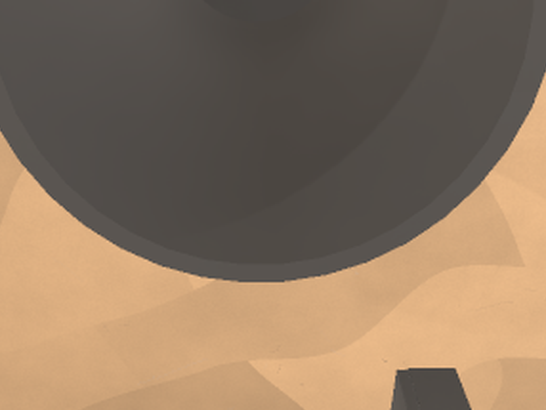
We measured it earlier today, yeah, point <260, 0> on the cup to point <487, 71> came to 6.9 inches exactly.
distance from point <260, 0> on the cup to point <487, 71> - 6.9 inches
